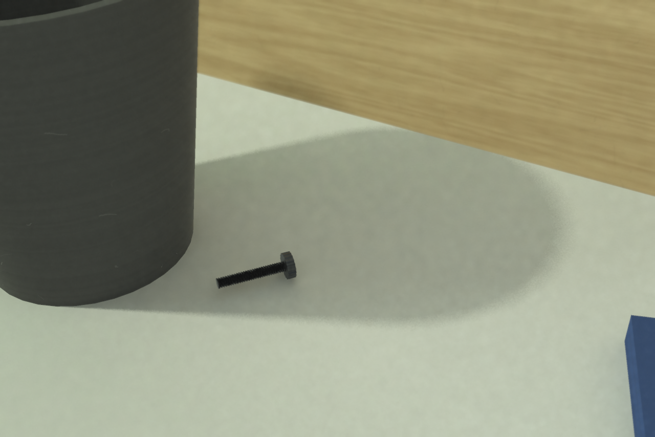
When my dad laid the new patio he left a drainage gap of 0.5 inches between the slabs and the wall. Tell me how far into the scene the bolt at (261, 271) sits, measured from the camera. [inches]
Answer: The depth is 8.2 inches.
